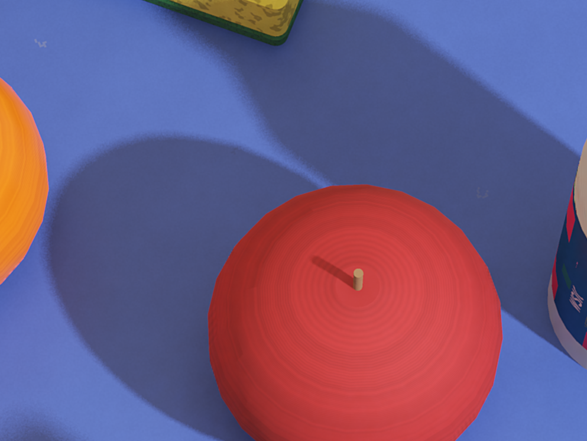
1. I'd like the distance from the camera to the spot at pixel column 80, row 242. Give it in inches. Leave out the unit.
32.5
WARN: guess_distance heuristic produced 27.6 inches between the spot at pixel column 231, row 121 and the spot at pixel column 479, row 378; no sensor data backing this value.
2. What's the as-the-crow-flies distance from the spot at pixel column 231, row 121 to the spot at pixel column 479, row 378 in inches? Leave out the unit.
5.1
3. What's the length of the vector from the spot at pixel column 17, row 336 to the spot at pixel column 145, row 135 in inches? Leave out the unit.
2.9
